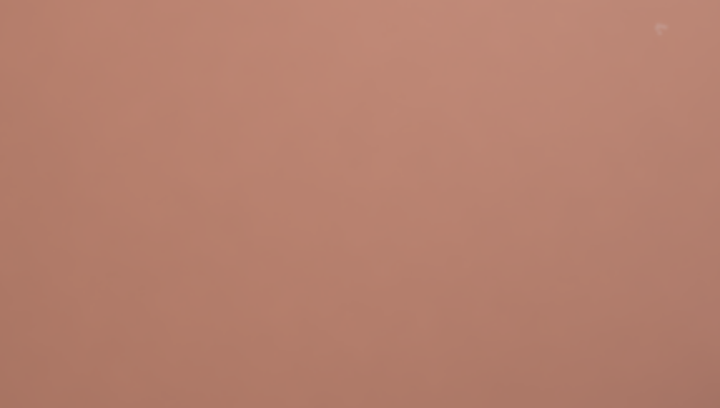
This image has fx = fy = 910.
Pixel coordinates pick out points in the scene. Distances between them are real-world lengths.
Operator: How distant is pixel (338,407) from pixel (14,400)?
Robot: 0.057 m.
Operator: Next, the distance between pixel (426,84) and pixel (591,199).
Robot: 0.033 m.
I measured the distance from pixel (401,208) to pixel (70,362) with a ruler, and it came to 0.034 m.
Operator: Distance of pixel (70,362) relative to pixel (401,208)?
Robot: 0.034 m.
